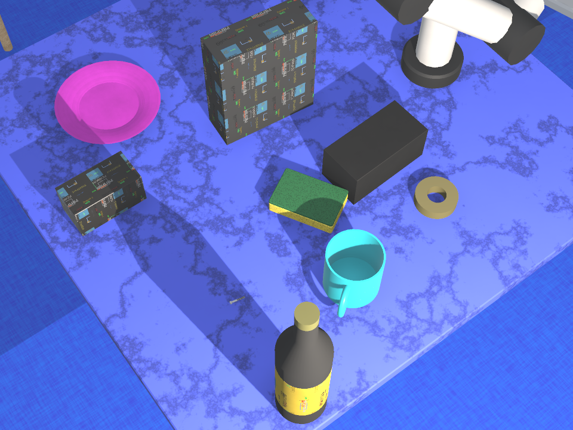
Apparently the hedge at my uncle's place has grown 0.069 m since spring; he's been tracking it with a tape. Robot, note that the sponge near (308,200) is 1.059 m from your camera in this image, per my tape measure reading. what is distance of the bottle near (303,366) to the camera about 0.808 m
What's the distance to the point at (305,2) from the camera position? about 1.258 m
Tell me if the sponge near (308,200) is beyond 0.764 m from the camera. yes
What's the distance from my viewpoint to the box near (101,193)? about 1.028 m
